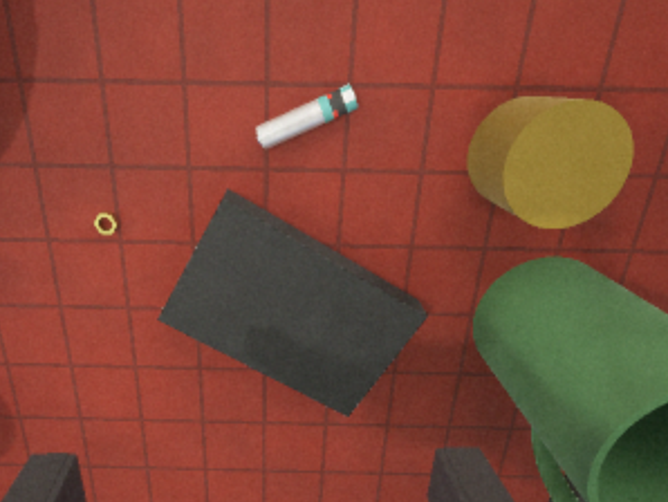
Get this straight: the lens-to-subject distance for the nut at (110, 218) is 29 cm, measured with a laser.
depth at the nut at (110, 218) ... 29 cm
